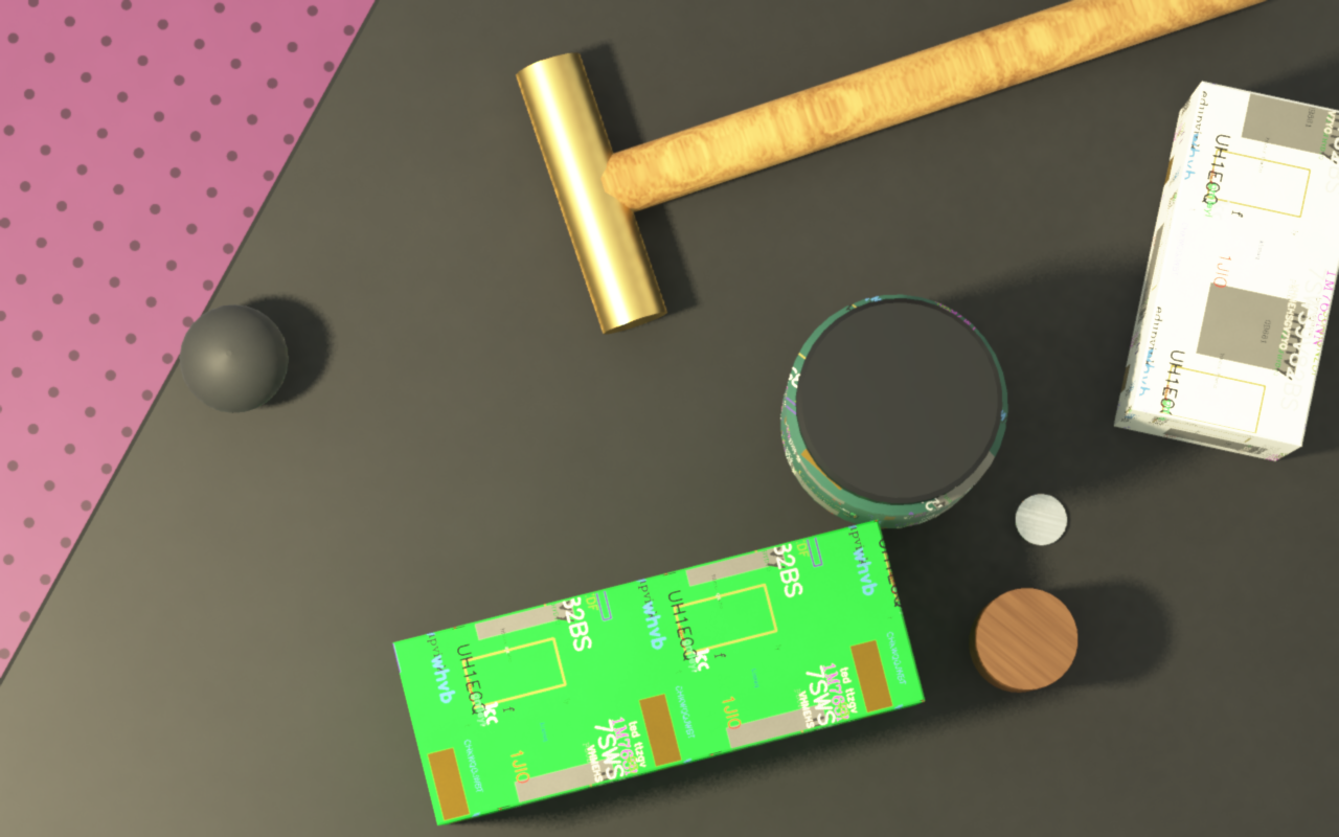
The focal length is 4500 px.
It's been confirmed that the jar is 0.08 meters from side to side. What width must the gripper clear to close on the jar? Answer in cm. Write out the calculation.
Physical size = 8.0 cm, as given
So the width is 8.0 cm.
